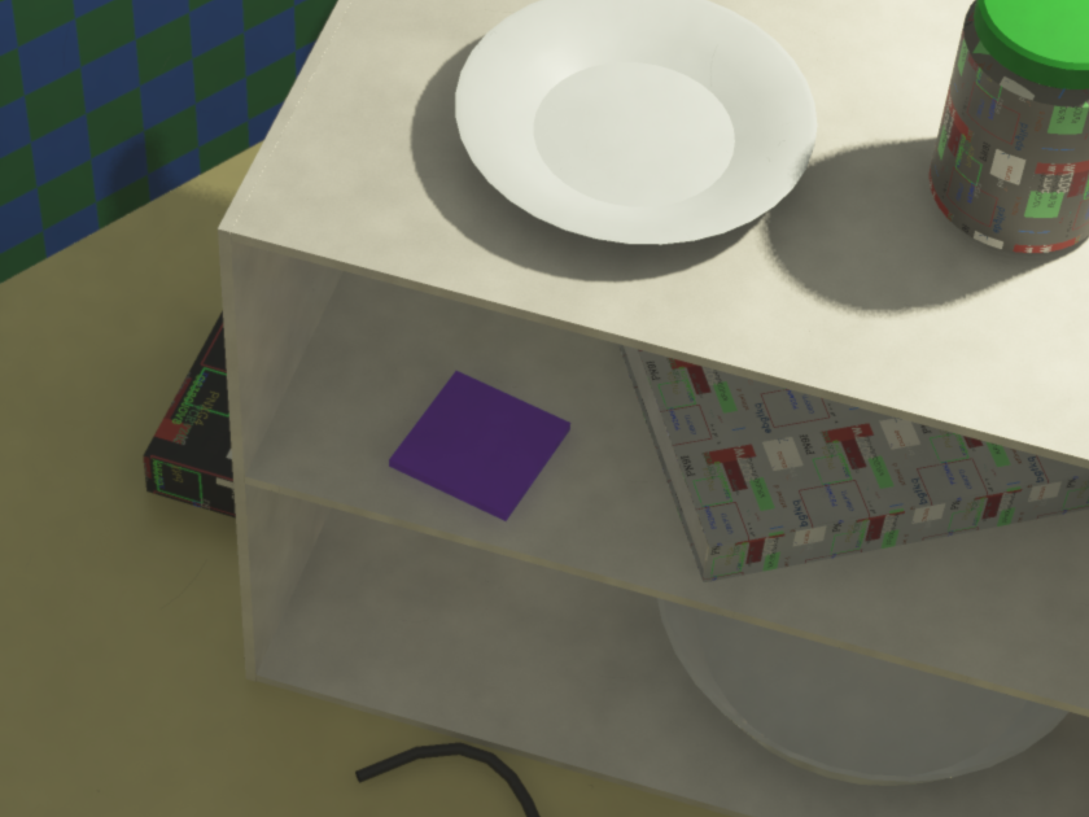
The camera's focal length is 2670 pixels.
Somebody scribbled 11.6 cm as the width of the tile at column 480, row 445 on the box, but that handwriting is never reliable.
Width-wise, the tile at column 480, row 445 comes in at 6.4 cm.
